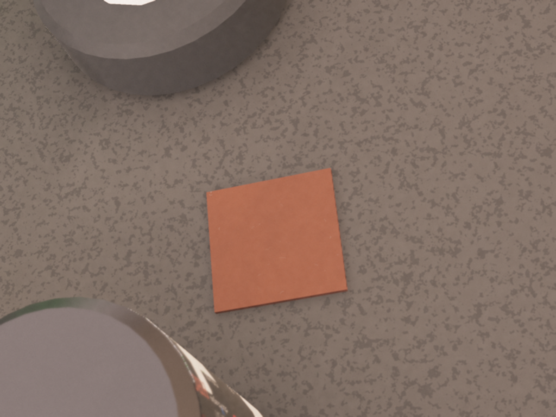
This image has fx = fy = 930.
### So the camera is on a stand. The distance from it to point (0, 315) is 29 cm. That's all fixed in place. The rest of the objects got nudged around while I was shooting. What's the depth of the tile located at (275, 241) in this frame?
Approximately 27.6 cm.

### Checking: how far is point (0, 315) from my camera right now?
29 cm.

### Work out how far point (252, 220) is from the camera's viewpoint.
Approximately 28.1 cm.

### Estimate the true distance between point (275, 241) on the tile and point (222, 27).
Approximately 6.9 cm.

